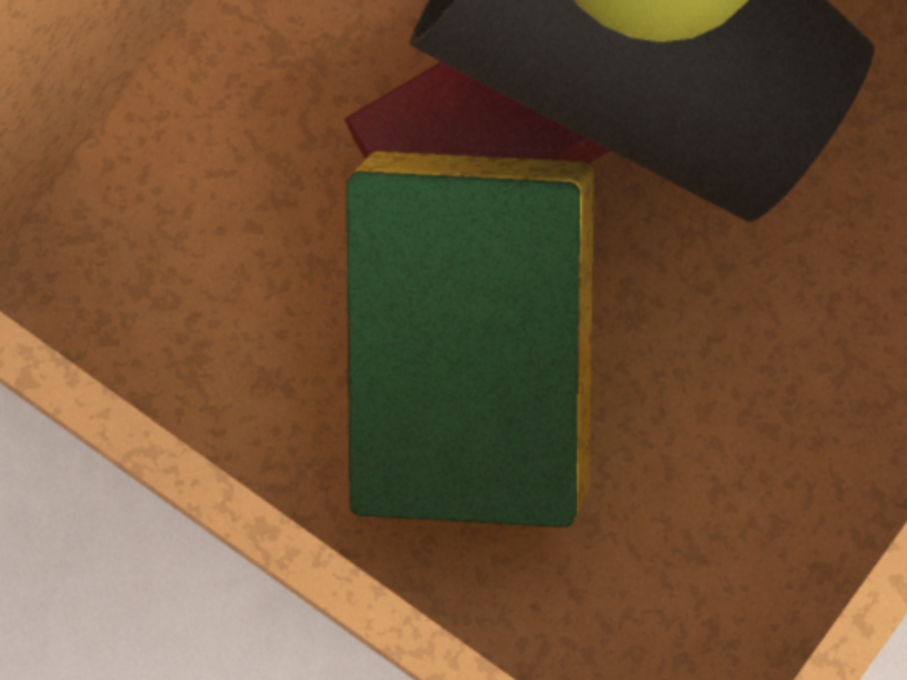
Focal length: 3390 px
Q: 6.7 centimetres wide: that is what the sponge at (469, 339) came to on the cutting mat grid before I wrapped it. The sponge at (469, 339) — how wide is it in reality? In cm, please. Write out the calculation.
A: True span = 6.7 cm (your figure)
There's nothing to calculate: the width is 6.7 cm.
